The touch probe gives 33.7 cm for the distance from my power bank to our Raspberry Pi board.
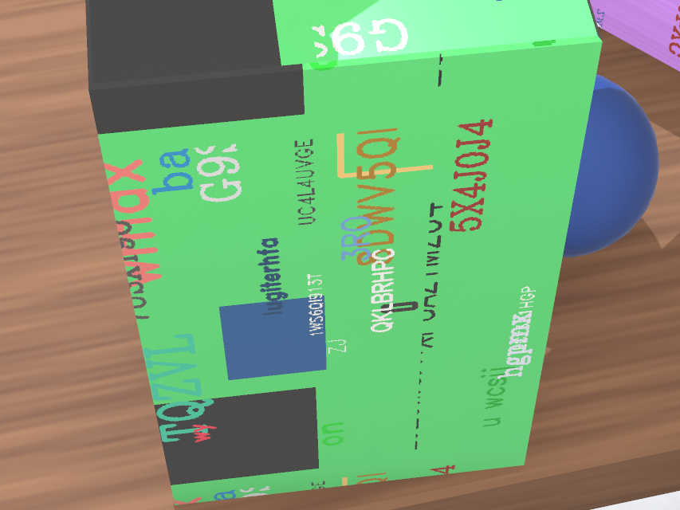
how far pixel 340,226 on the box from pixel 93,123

It's about 18.7 cm.

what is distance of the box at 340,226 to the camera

The depth is 31.3 cm.

